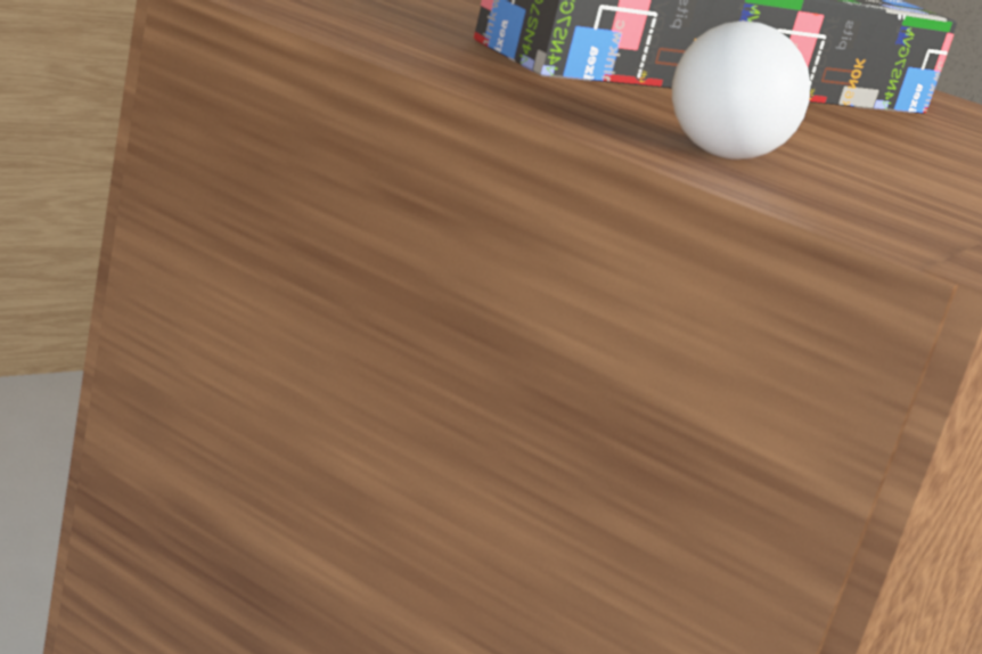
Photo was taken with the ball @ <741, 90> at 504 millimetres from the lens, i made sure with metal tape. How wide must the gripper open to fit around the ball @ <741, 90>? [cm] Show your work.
Depth ≈ 50.4 cm (as stated)
Opposite edges: (672, 90), (808, 90)
Apparent size = 808 - 672 = 136 px
Focal length ≈ 1510 px
True size = depth · apparent size / focal length = 50.4 · 136 / 1510 = 4.5 cm
